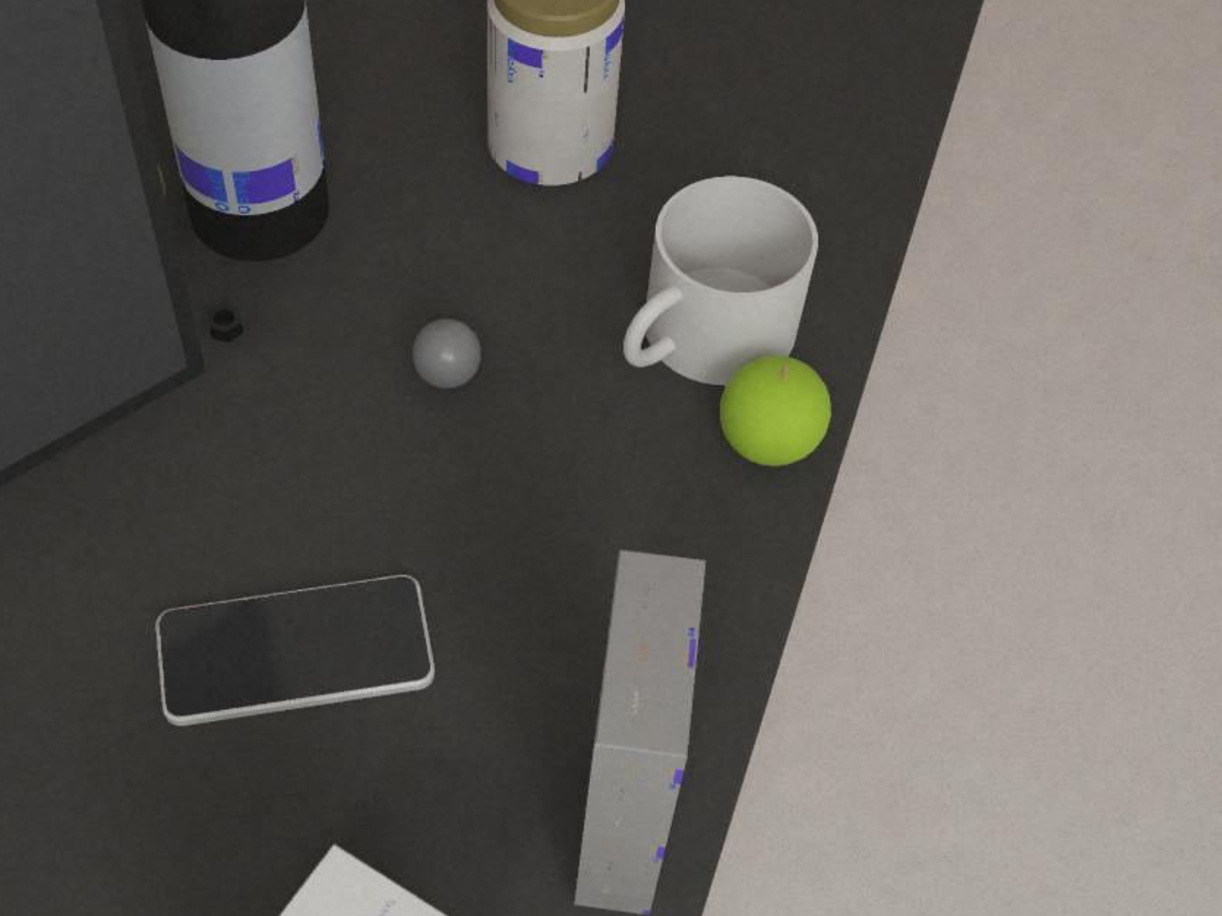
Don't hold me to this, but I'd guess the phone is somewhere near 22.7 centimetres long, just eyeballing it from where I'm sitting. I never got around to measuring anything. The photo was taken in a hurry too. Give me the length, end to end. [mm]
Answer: 141
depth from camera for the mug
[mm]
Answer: 992
